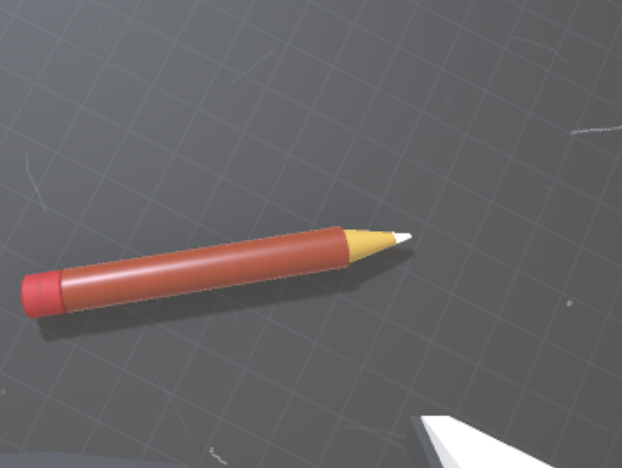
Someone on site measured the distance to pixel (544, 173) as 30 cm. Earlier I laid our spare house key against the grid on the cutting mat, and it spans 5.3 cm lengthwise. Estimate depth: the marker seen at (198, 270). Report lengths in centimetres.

24.8

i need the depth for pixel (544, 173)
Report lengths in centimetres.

30

